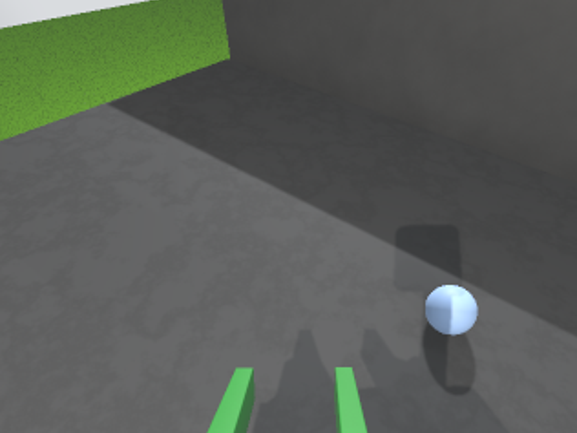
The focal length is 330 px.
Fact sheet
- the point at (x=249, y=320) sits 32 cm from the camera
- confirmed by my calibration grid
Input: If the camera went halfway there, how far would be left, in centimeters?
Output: 16
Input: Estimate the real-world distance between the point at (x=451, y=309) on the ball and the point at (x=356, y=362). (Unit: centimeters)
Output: 10
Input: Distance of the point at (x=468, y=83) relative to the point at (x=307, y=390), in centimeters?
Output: 54
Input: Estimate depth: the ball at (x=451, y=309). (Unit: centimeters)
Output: 27
